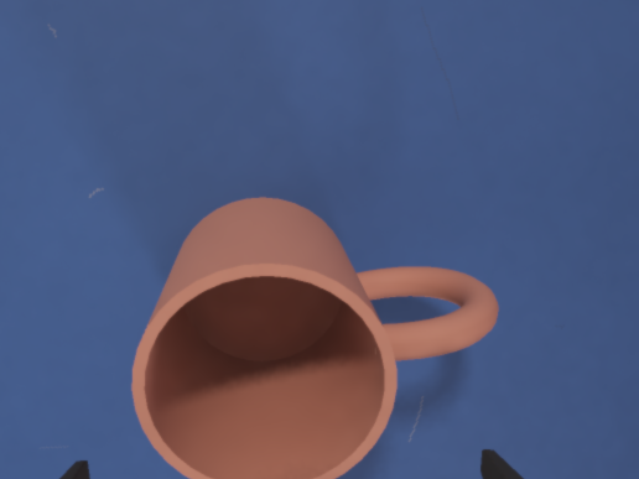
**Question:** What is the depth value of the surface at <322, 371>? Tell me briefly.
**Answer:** The surface at <322, 371> sits 7.6in from the camera.

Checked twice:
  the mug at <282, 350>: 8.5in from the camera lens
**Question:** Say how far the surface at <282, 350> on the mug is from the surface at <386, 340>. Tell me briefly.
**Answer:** Between the surface at <282, 350> on the mug and the surface at <386, 340>, the distance is 3.3in.

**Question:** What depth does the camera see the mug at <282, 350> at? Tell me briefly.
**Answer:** The range from the camera to the mug at <282, 350> is 8.5in.

